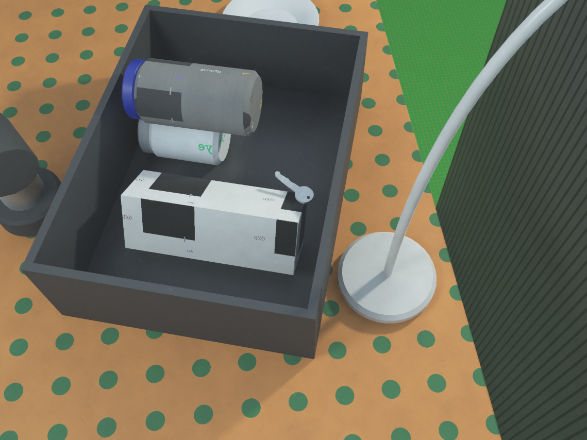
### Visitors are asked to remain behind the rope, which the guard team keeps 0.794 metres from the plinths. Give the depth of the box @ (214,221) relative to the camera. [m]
0.68

